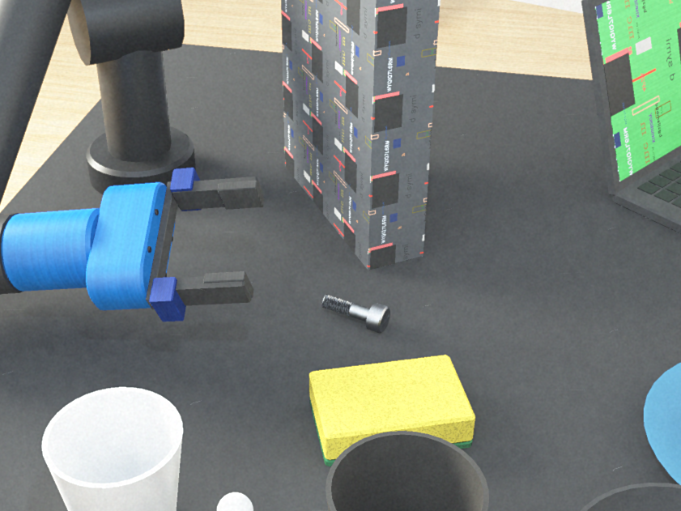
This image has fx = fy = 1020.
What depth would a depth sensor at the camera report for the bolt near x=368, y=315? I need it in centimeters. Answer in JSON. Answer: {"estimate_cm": 82.3}
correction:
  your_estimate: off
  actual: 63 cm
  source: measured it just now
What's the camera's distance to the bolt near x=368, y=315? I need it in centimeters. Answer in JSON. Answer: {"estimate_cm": 63}
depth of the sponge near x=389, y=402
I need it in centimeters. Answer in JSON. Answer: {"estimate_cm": 55.4}
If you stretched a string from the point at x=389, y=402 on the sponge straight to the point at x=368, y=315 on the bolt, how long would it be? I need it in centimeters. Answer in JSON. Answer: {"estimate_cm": 8.8}
